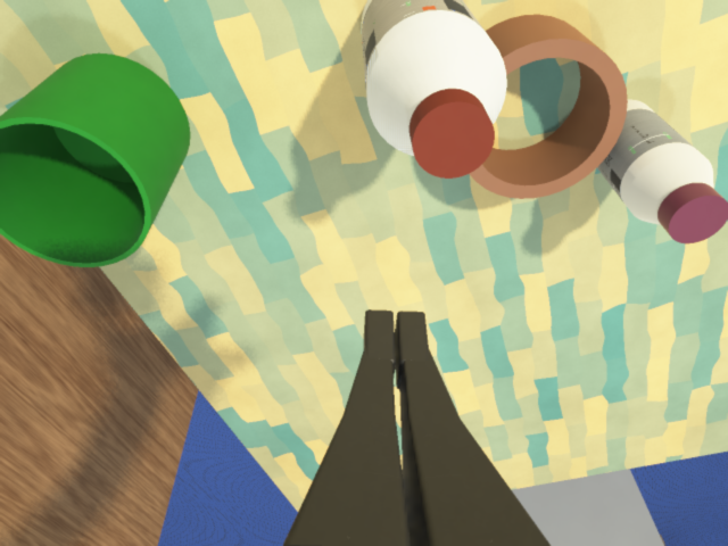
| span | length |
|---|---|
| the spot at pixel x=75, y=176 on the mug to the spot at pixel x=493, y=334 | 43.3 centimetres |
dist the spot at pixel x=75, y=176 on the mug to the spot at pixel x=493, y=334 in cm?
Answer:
43.3 centimetres.
